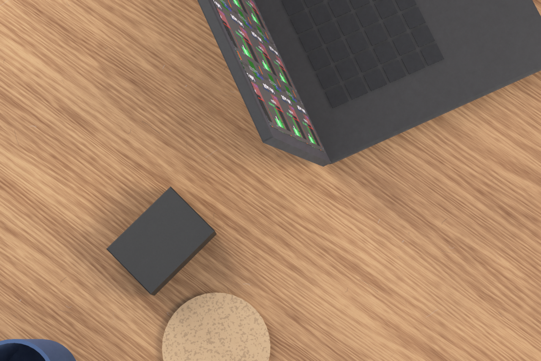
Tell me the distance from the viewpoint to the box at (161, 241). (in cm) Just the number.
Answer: 79.1
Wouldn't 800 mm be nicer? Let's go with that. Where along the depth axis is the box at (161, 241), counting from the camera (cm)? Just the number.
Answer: 79.1
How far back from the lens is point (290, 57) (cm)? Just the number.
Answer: 83.5
